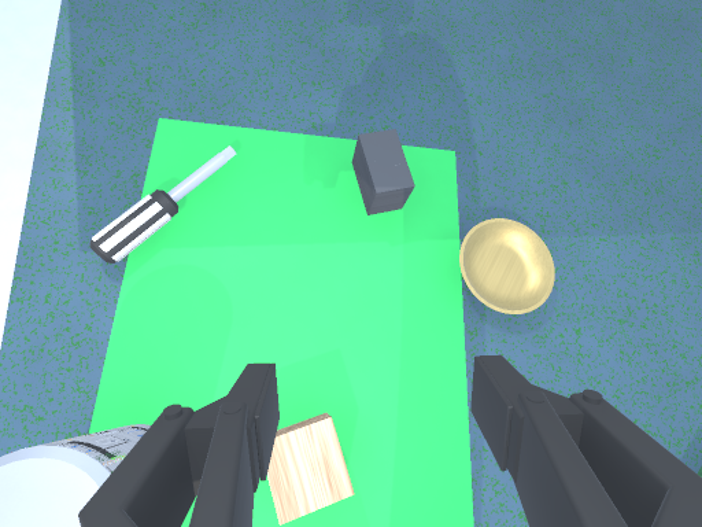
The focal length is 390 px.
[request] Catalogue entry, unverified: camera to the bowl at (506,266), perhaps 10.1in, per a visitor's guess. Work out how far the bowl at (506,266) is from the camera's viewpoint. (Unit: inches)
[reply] 13in
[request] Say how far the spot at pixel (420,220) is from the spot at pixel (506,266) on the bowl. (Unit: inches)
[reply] 3.2in
